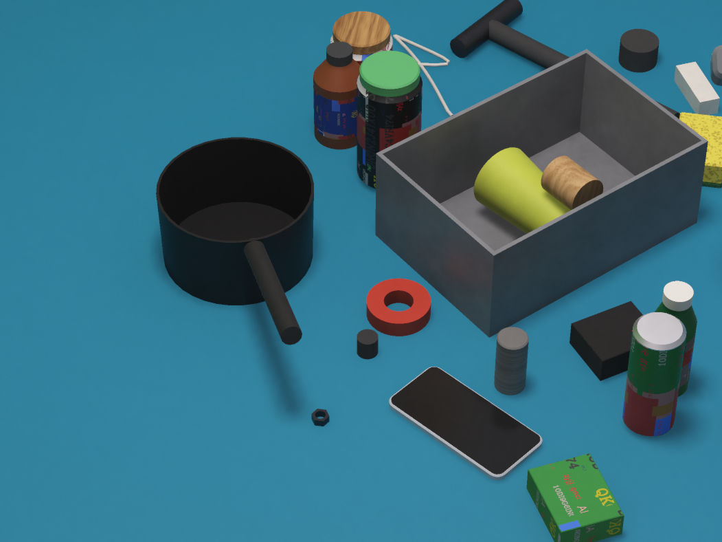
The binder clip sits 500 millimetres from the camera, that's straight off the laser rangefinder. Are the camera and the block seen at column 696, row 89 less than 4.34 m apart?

Yep.

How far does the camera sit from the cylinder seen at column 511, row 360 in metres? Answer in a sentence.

Measured from the camera, the cylinder seen at column 511, row 360 is 2.36 m away.

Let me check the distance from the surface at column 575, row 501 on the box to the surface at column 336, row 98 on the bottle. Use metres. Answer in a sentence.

Going straight from the surface at column 575, row 501 on the box to the surface at column 336, row 98 on the bottle covers 0.61 m.

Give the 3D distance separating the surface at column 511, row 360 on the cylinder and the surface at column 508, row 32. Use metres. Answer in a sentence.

Measured in 3D, the distance from the surface at column 511, row 360 on the cylinder to the surface at column 508, row 32 is 0.58 m.

